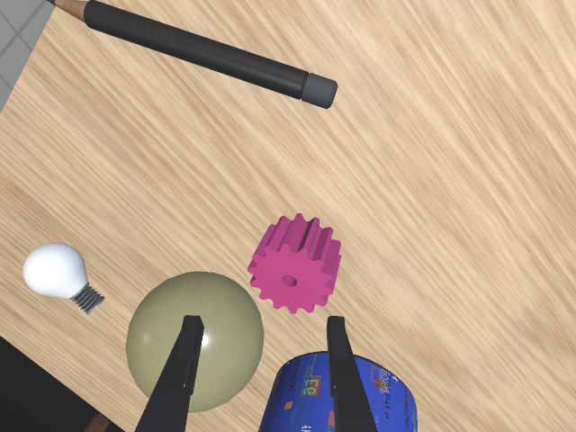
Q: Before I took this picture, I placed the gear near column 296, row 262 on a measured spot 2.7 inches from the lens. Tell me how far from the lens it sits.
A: 2.7 inches.
